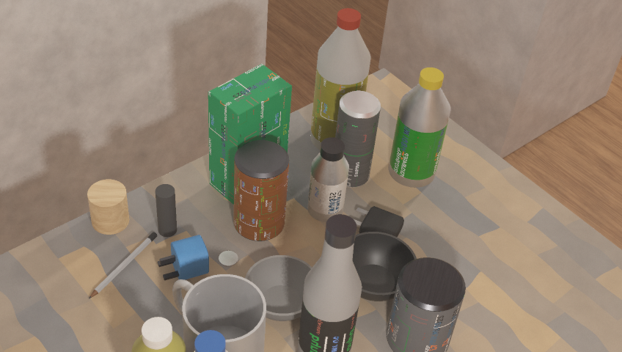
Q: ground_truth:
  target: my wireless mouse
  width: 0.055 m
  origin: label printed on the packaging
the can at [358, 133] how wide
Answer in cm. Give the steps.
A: Depth ≈ 117.6 cm
Edge pixels: (335, 136), (374, 141)
Size in pixels = sqrt((374 - 335)^2 + (141 - 136)^2) = 39 px
Focal length ≈ 900 px
Actual size = depth * size in pixels / focal length = 117.6 * 39 / 900 = 5.1 cm
